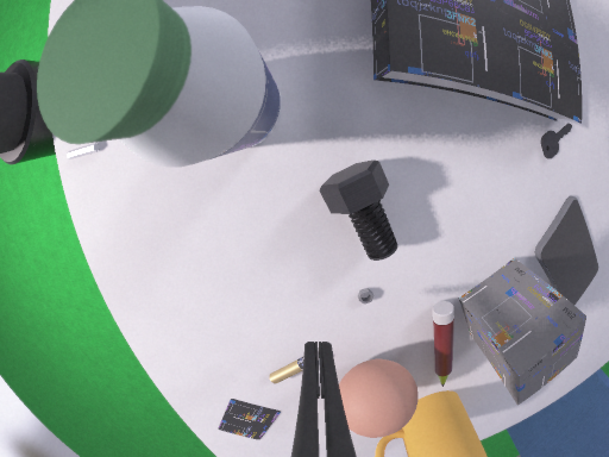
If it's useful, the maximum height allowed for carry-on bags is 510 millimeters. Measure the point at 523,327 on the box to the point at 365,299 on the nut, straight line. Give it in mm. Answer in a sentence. From the point at 523,327 on the box to the point at 365,299 on the nut it is 115 millimeters.
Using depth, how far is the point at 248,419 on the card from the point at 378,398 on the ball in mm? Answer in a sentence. From the point at 248,419 on the card to the point at 378,398 on the ball it is 171 millimeters.
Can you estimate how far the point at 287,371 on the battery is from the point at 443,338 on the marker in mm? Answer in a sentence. The vector from the point at 443,338 on the marker to the point at 287,371 on the battery has a length of 128 millimeters.
